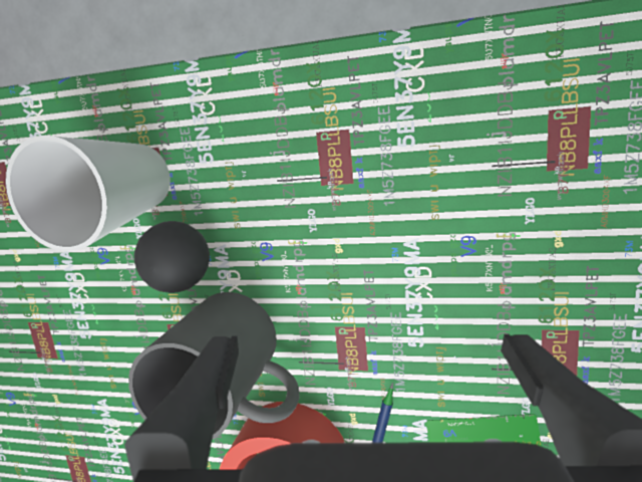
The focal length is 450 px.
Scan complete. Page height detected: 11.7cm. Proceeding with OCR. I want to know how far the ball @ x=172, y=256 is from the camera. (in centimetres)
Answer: 32.9cm
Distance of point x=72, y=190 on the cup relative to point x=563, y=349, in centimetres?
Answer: 38.5cm
